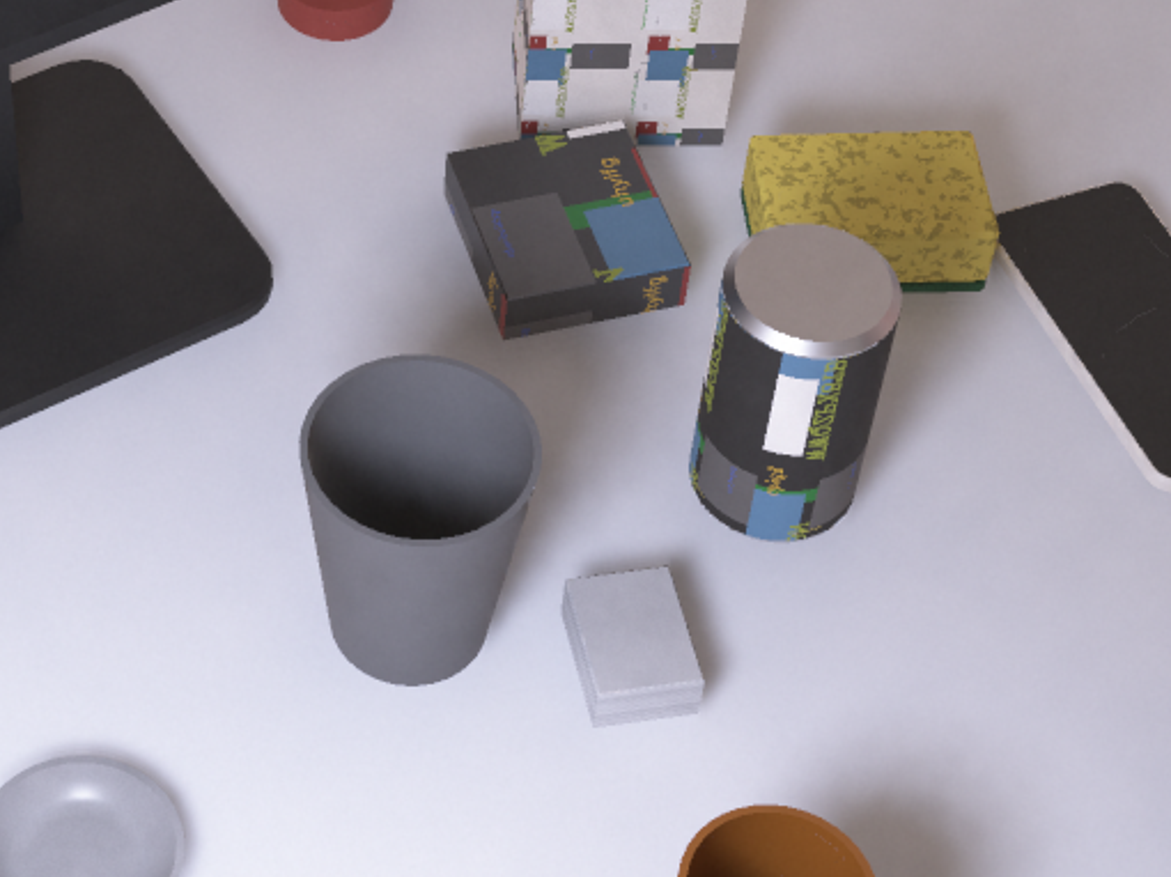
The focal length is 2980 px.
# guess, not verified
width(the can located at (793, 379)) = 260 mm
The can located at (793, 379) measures 63 mm across.
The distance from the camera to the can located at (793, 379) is 1094 mm.
